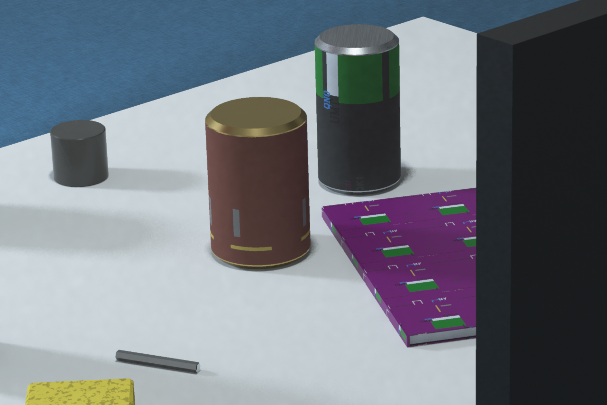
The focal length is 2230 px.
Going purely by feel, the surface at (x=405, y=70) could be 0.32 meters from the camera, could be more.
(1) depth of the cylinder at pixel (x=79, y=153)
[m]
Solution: 1.77 meters, roughly.
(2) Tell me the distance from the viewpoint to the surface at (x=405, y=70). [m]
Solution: Looks like 2.02 meters.
